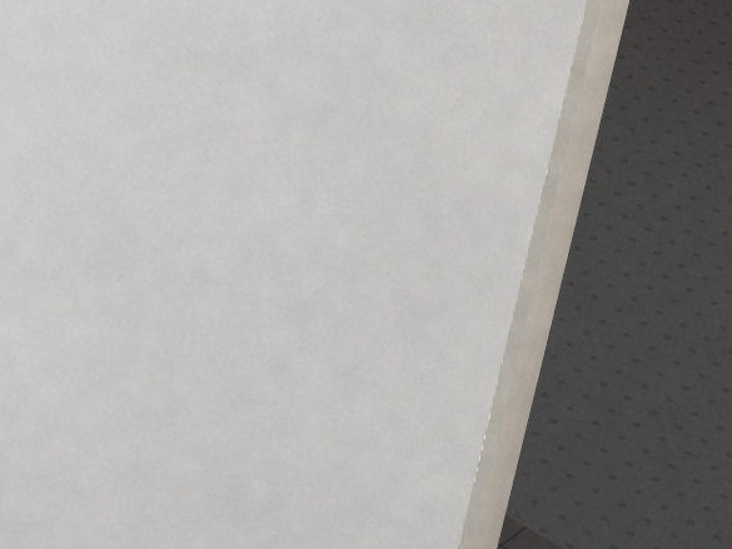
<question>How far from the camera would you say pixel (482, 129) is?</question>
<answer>100.6 centimeters</answer>
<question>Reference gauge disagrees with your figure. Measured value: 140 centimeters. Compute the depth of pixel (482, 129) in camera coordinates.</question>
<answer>140 centimeters</answer>
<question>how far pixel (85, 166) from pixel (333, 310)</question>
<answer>10.5 centimeters</answer>
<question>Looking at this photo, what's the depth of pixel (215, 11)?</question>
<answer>139.6 centimeters</answer>
